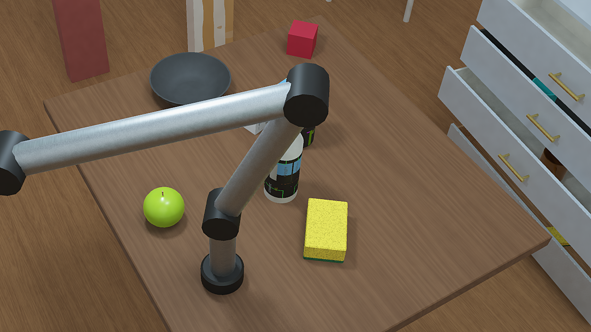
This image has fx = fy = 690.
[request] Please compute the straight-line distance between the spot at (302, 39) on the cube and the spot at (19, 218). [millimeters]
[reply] 1275
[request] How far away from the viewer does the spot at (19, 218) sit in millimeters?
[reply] 2266
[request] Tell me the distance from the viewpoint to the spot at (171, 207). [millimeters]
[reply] 1159
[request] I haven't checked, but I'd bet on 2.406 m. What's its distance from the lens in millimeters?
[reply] 1159
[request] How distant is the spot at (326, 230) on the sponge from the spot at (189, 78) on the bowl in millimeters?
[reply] 500
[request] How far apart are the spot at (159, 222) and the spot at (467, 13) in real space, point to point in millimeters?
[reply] 2519
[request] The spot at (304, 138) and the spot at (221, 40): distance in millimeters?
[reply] 1598
